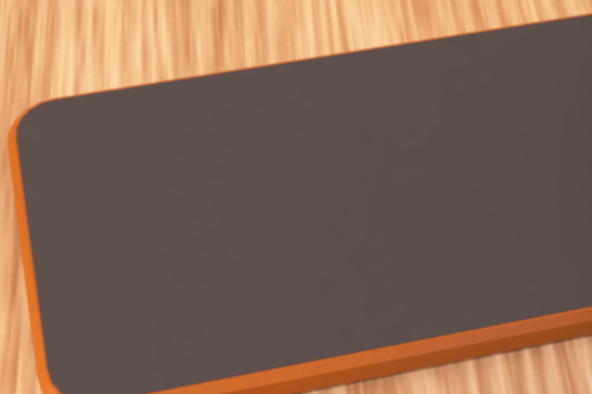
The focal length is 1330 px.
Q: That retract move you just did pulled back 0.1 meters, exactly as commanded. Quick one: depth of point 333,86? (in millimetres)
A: 275 millimetres
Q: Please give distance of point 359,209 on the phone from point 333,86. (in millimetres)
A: 32 millimetres
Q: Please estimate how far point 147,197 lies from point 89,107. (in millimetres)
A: 27 millimetres
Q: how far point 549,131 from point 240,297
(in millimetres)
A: 73 millimetres
